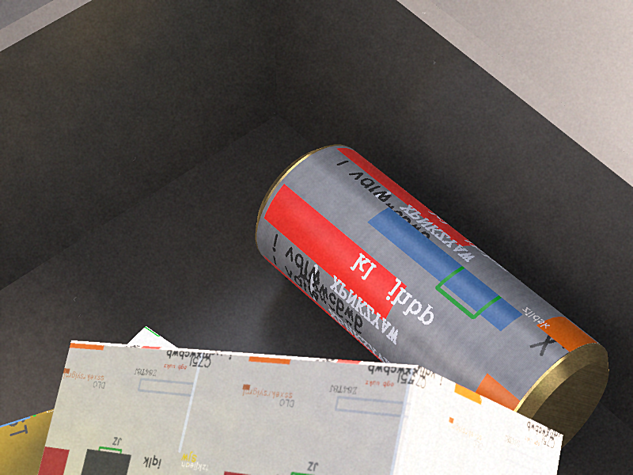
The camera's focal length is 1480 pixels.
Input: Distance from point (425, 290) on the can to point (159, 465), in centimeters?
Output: 14.4
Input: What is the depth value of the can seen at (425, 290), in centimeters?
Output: 50.2
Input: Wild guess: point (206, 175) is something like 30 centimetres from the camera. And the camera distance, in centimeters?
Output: 61.4
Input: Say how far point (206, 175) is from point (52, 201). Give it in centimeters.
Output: 7.4
